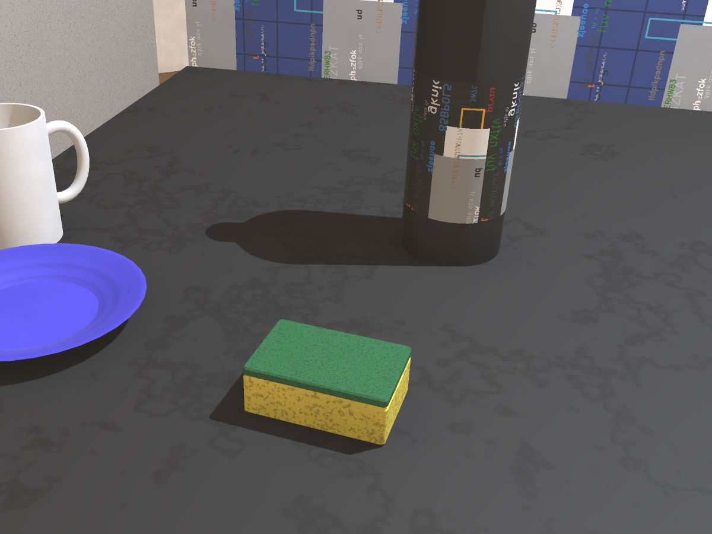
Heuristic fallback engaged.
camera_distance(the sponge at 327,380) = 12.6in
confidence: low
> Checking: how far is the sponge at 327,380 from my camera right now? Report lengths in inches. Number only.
17.7
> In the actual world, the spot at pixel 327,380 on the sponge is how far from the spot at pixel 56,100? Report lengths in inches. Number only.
24.9
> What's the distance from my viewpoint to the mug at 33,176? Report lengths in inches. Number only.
24.3
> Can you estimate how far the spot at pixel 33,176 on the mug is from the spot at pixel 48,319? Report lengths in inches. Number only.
5.3
